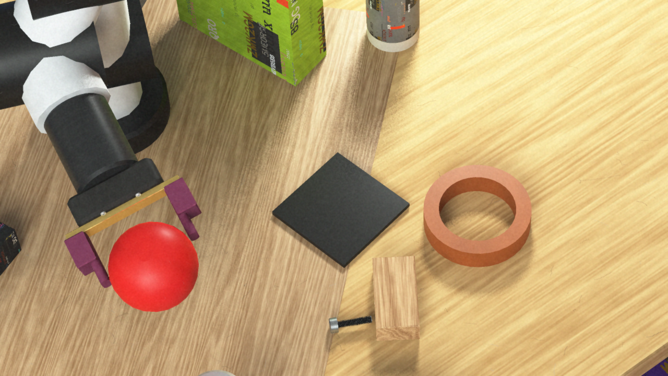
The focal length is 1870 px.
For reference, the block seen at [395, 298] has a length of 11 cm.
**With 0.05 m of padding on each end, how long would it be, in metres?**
0.21

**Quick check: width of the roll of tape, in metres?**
0.14

